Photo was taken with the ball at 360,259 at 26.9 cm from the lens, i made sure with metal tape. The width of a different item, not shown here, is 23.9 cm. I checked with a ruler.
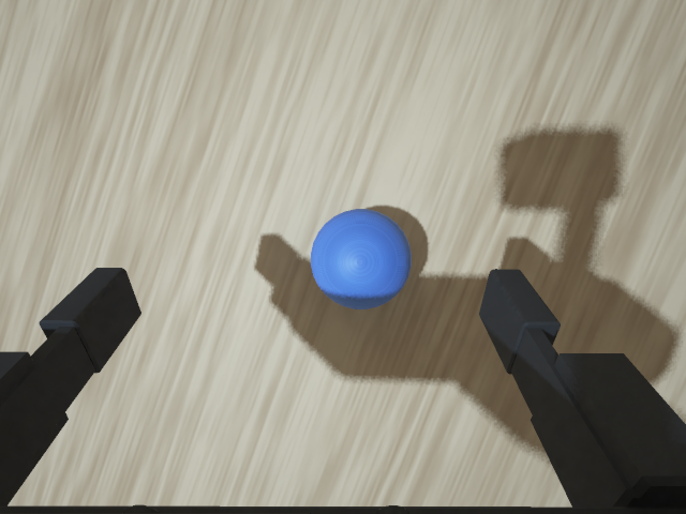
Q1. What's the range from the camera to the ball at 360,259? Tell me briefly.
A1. I'll go with the given 26.9 cm.

